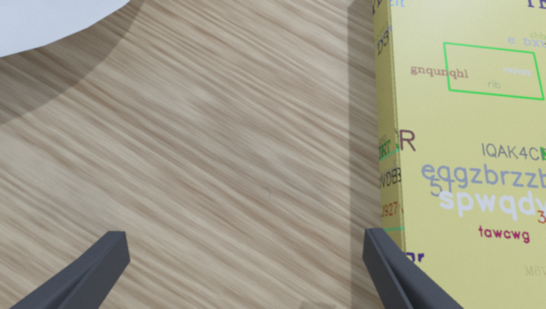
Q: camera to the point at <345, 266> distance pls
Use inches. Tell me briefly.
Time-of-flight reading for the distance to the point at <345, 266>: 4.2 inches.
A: The camera is 4.2 inches from the point at <345, 266>.
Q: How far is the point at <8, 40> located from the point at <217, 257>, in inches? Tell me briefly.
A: 4 inches
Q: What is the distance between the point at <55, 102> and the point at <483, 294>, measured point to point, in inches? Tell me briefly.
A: Straight line: 6.3 inches.
